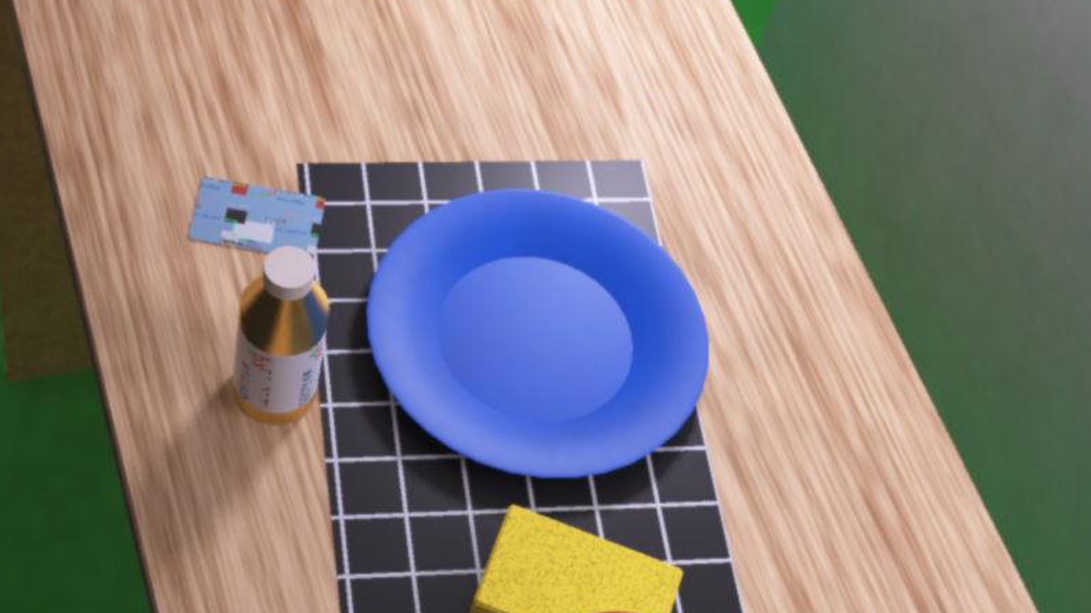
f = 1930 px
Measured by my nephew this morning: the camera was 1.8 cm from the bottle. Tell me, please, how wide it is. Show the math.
1.8 cm can't be right, so I'll go by the picture.
Depth ≈ 116.2 cm
Edges: (236, 330), (323, 340)
Span in pixels = √((323 − 236)² + (340 − 330)²) = 88 px
True span = depth × span in pixels / focal length = 116.2 × 88 / 1930 = 5.3 cm
